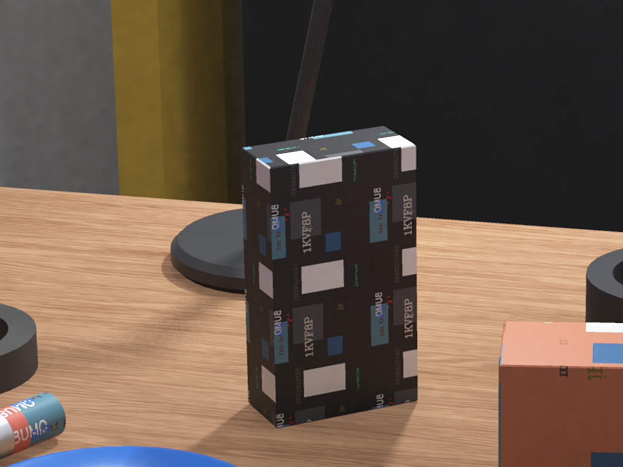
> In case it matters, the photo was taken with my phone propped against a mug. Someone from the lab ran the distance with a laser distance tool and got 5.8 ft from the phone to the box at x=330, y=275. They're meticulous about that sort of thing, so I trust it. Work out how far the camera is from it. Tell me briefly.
Based on your figure, 5.8 ft.
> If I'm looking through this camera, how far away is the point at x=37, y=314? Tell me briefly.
6.5 ft from the camera.
